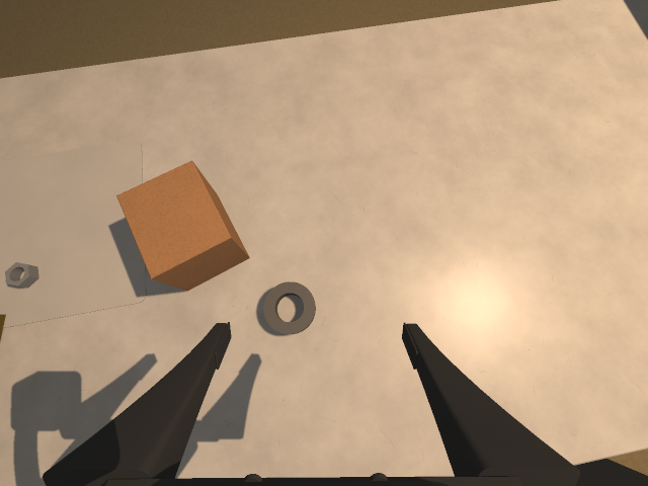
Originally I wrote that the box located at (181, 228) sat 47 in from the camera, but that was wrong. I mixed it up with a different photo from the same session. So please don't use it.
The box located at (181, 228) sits 12 in from the camera.
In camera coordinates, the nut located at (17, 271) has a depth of 15 in.
